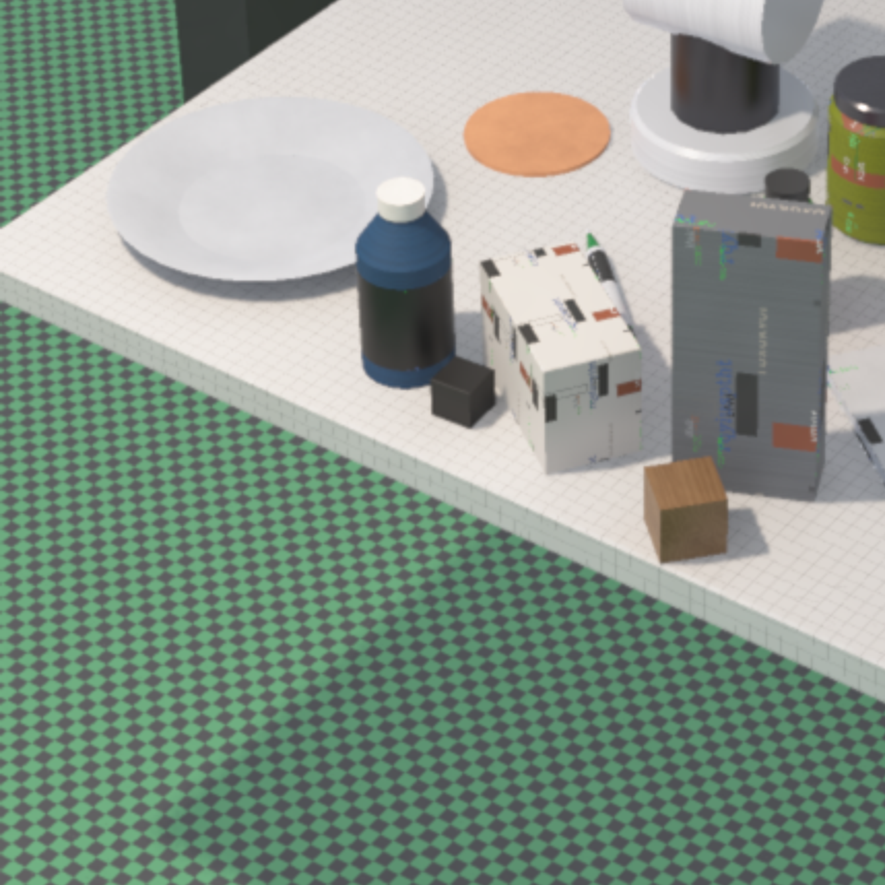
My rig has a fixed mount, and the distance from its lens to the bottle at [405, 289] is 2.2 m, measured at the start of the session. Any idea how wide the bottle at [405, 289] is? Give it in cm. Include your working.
Distance = 220.0 cm (from the question)
Edges: (357, 286), (451, 280)
Apparent size = √((451 − 357)² + (286 − 280)²) = 94 px
Focal length ≈ 3440 px
Real size = distance × apparent size ÷ focal length = 220.0 × 94 ÷ 3440 = 6.0 cm
